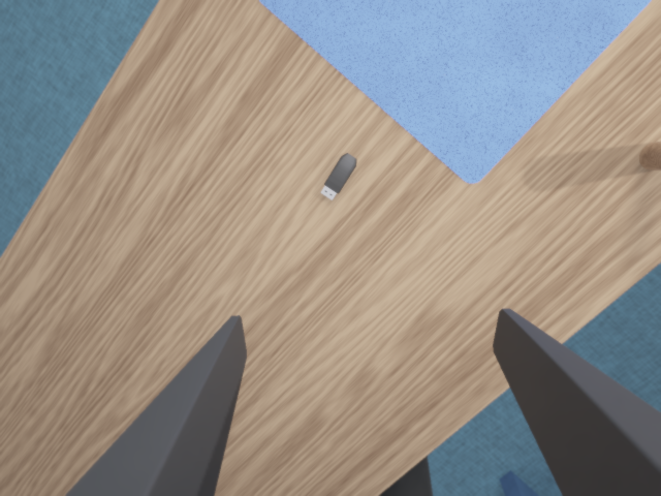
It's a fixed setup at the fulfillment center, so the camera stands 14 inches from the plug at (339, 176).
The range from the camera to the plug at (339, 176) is 14 inches.
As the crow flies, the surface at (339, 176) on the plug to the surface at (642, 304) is 47.7 inches.
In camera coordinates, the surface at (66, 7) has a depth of 47.4 inches.
